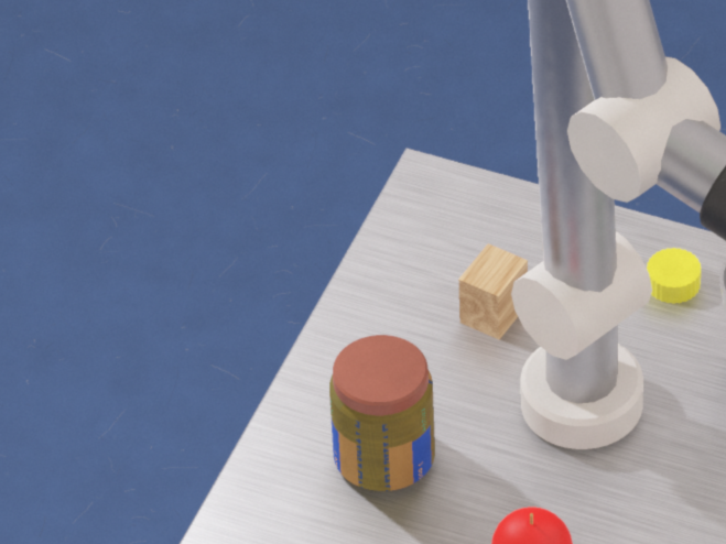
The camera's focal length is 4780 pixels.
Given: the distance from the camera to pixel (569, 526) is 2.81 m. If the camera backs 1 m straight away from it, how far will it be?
3.81 m.

